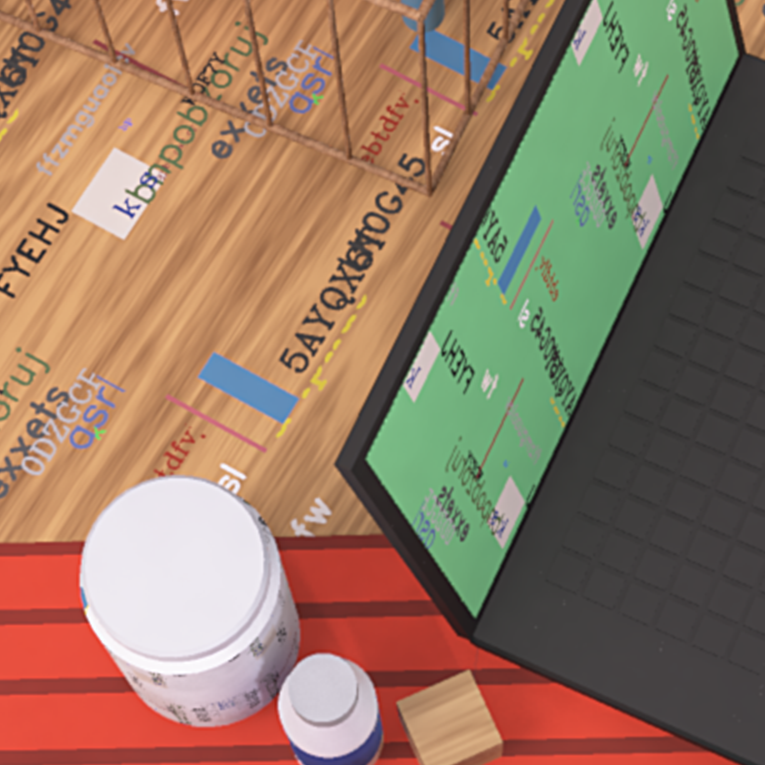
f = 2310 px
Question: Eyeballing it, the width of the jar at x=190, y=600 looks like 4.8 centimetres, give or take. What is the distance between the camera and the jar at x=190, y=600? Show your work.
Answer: Physical span: about 8.5 cm
Opposite edges: (96, 632), (282, 570)
Span in the image = sqrt((282 - 96)^2 + (632 - 570)^2) = 196 px
Distance = focal length * physical span / span in the image = 2310 * 8.5 / 196 = 100.2 cm
